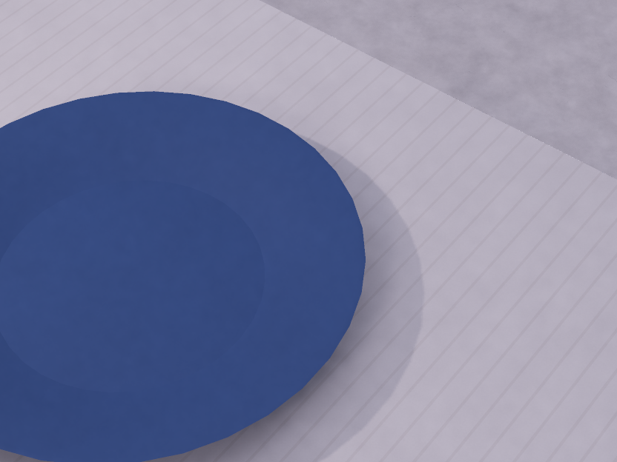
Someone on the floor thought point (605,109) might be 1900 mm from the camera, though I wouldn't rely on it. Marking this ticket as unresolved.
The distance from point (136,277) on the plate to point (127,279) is 5 mm.
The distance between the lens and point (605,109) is 2120 mm.
